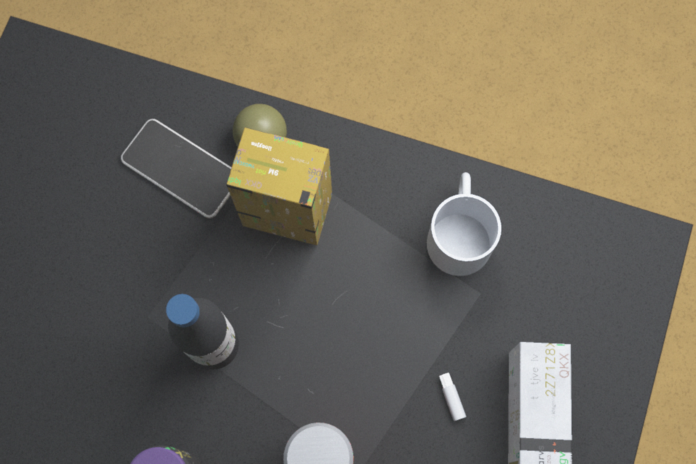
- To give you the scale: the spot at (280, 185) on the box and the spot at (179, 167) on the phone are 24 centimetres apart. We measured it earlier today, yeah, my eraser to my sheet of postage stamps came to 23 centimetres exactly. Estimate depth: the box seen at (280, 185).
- 112.5 centimetres.
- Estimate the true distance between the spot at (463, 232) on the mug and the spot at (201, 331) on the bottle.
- 39.2 centimetres.
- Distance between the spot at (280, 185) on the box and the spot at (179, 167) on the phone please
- 24 centimetres.
